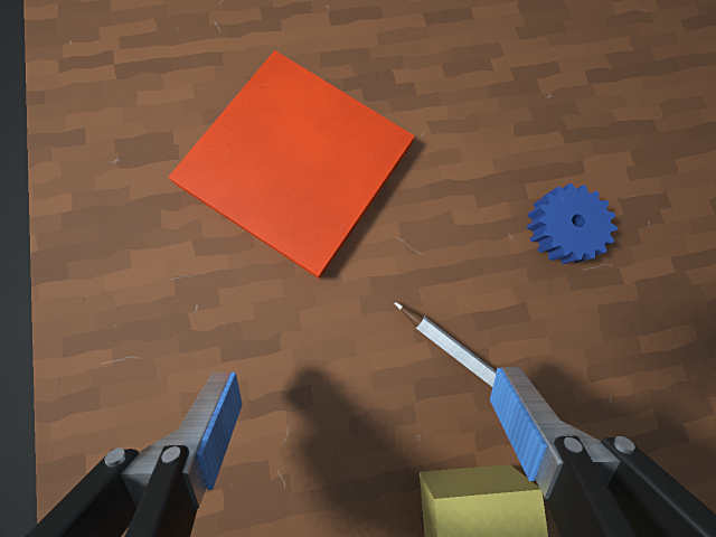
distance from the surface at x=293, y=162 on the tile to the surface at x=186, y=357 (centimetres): 10.6
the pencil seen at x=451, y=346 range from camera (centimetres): 15.6
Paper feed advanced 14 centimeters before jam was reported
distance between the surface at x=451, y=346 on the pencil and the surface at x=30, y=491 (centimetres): 101.3
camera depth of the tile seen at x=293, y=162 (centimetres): 16.7
